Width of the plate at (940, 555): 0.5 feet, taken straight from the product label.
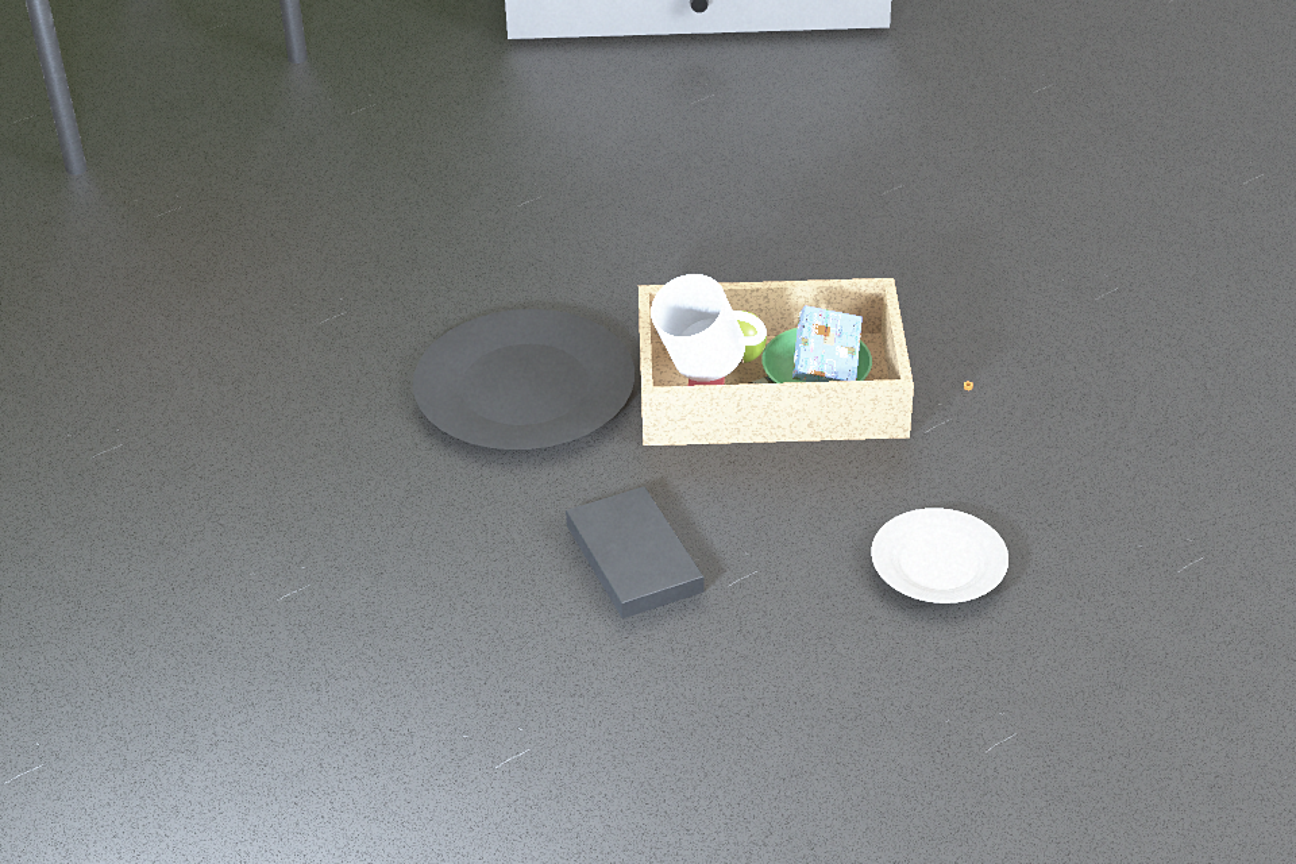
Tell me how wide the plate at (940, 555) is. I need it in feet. 0.5 feet.
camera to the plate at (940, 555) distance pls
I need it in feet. Approx. 7.9 feet.
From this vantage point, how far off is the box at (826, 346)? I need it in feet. Approx. 8.5 feet.
